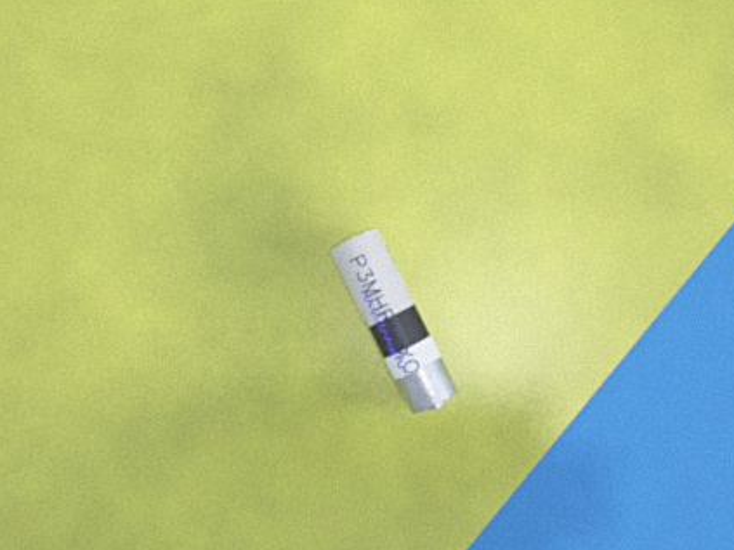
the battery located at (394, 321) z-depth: 0.218 m
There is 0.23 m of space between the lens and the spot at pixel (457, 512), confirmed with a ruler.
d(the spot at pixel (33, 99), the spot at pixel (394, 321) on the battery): 0.121 m
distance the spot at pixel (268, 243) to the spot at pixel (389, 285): 0.039 m
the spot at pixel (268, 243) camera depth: 0.234 m
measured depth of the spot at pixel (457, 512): 0.23 m
